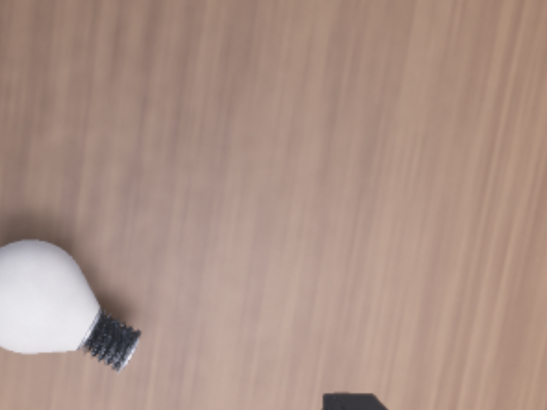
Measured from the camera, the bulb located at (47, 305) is 20.2 cm away.
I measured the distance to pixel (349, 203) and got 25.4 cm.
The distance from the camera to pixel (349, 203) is 25.4 cm.
